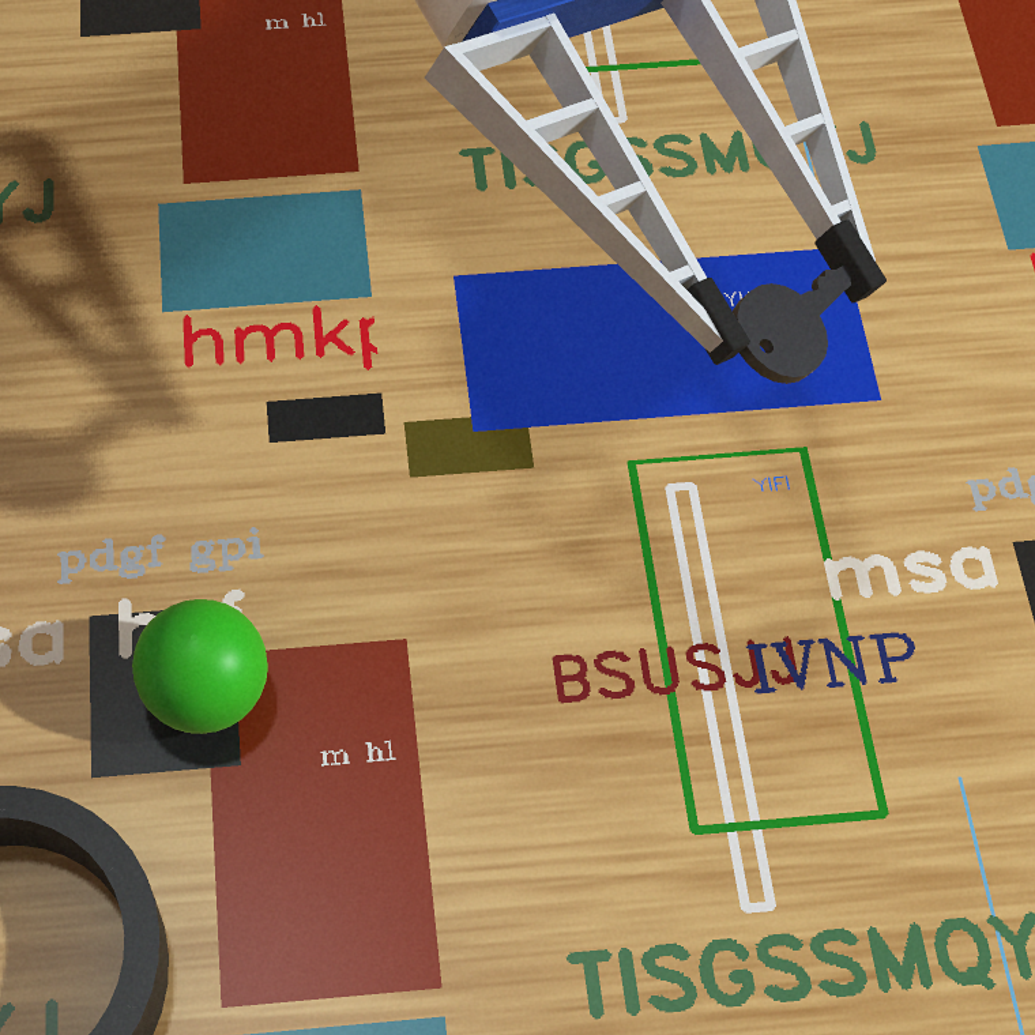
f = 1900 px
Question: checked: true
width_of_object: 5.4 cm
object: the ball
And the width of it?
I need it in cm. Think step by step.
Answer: Physical span = 5.4 cm (as stated)
Answer: 5.4 cm
